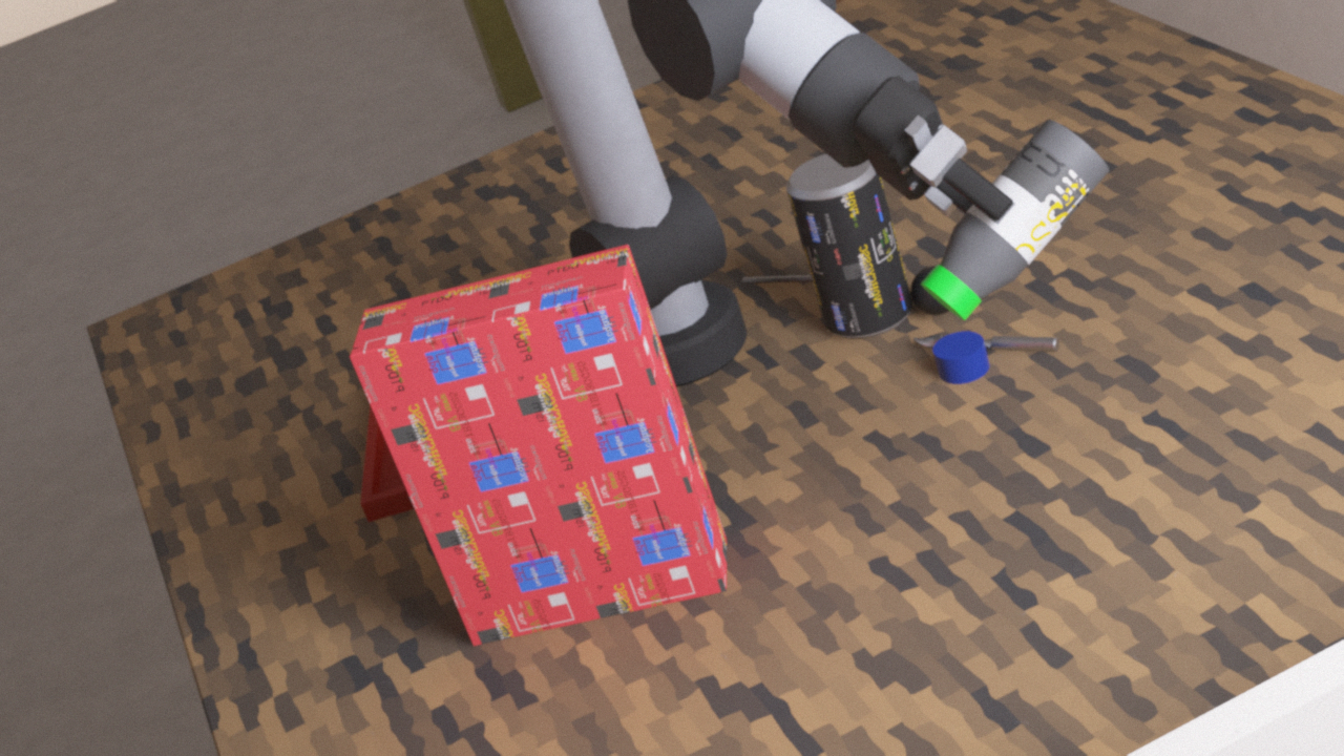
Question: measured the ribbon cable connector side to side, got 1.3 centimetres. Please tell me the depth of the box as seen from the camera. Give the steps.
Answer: Real size ≈ 17.0 cm
Edges: (410, 495), (681, 405)
Size in pixels = √((681 − 410)² + (495 − 405)²) = 286 px
Focal length ≈ 1970 px
Distance = focal length × real size / size in pixels = 1970 × 17.0 / 286 = 117.1 cm
